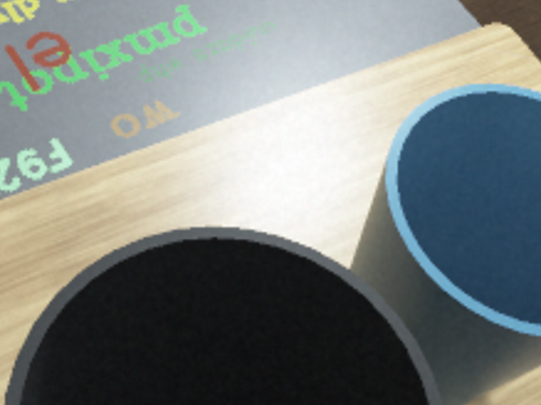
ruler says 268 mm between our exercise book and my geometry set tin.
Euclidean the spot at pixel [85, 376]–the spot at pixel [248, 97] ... 175 mm
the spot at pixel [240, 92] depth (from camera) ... 372 mm
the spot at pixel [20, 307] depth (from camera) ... 302 mm
